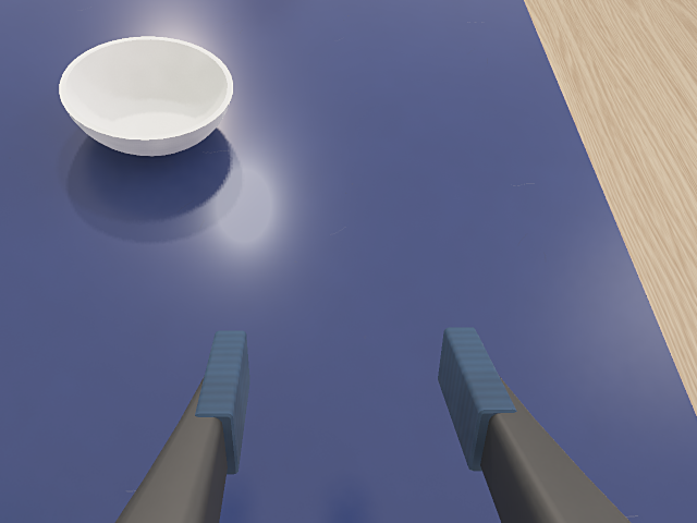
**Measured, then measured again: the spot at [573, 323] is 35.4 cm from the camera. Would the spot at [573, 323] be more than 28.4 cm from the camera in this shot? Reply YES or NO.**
YES

